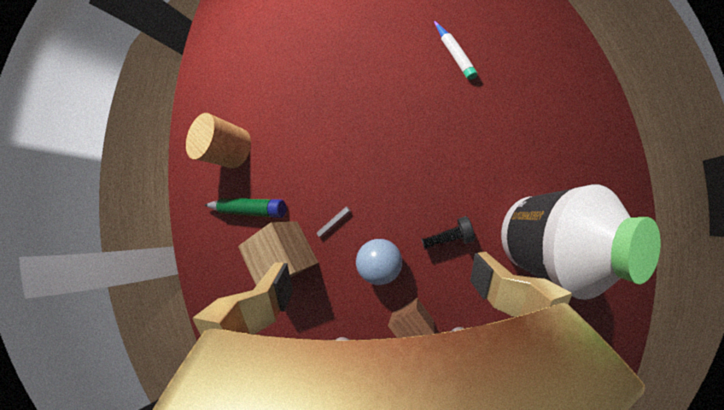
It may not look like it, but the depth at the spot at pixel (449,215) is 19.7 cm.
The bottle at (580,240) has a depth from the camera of 8 cm.
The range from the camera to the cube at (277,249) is 18.5 cm.
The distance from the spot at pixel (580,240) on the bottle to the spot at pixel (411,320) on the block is 13.7 cm.
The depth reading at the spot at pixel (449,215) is 19.7 cm.
